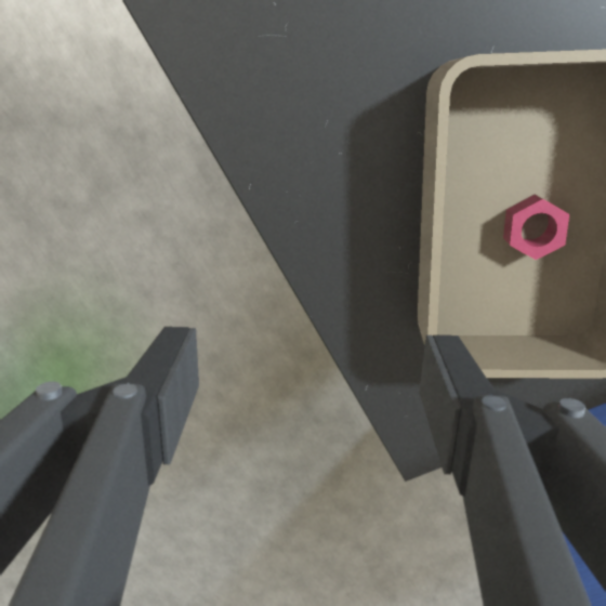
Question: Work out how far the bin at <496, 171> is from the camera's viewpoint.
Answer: 416 mm

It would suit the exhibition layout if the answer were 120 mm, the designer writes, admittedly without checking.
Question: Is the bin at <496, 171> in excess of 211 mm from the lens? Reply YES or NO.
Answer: YES

